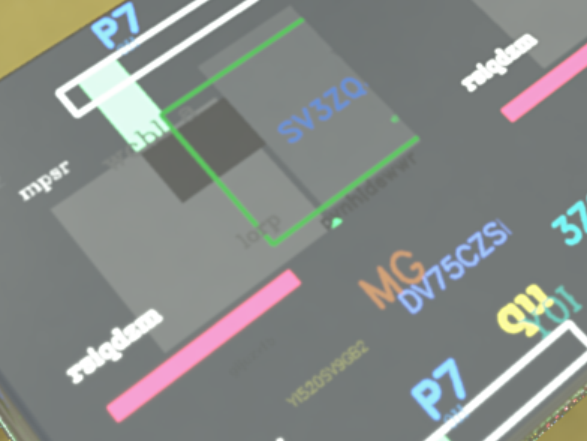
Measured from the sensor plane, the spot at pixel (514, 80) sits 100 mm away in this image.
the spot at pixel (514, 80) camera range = 100 mm
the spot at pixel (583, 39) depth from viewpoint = 102 mm
